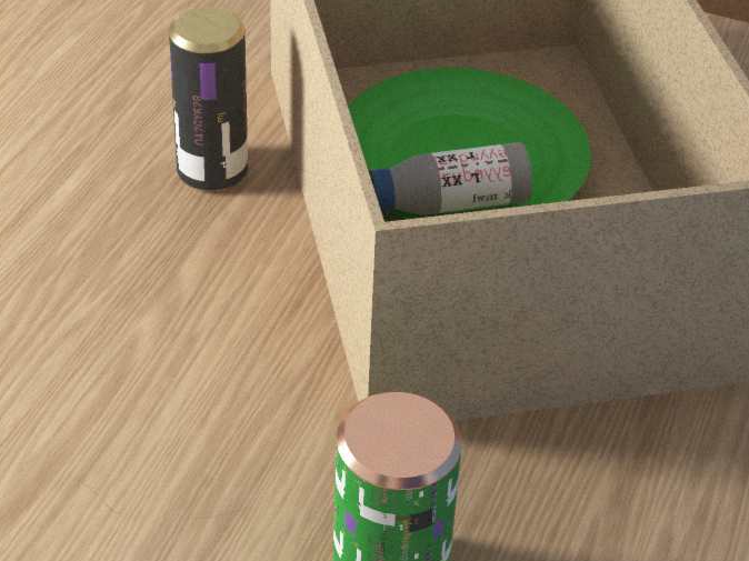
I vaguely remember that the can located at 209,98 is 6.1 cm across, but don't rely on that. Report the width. 5.2 cm
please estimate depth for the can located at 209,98 111.4 cm
